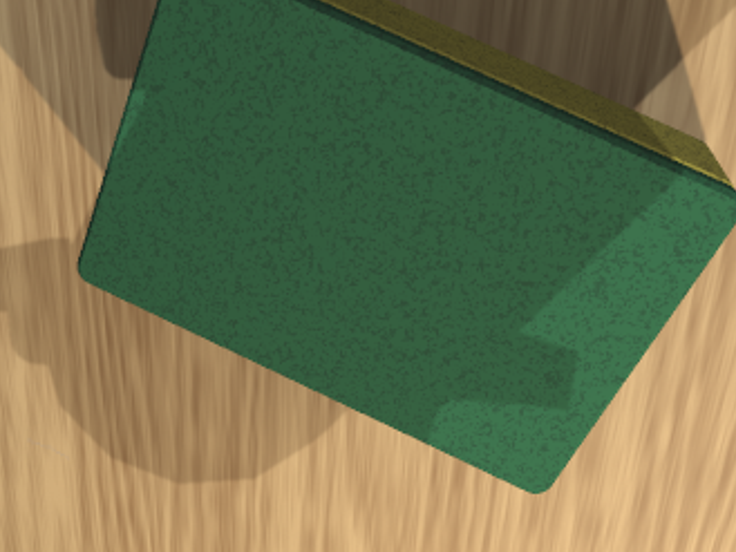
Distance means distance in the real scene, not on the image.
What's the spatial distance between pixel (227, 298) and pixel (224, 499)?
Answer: 9.2cm.
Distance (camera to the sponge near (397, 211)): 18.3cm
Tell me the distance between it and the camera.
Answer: 18.3cm.
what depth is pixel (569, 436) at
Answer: 19.5cm.
